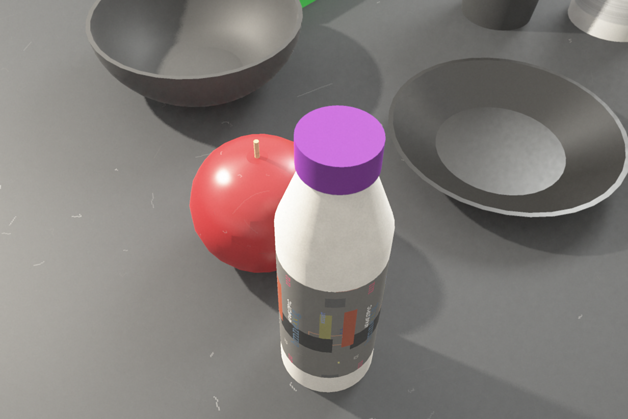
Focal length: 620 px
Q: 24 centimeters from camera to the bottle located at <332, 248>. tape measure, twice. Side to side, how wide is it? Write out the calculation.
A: Distance = 24.0 cm, as given
Endpoints: (276, 251), (391, 246)
Size in pixels = sqrt((391 - 276)^2 + (251 - 246)^2) = 115 px
Actual size = distance * size in pixels / focal length = 24.0 * 115 / 620 = 4.5 cm
